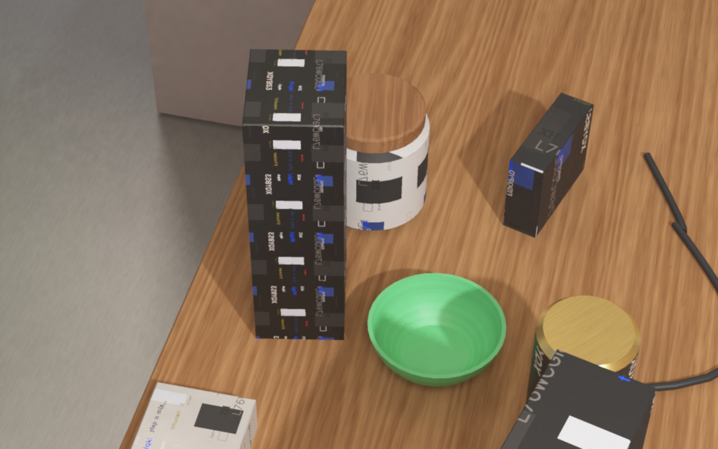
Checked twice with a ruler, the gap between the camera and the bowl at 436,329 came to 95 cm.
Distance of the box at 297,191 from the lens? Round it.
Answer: 85 cm
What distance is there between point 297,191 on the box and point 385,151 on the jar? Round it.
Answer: 12 cm
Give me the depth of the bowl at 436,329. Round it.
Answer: 95 cm
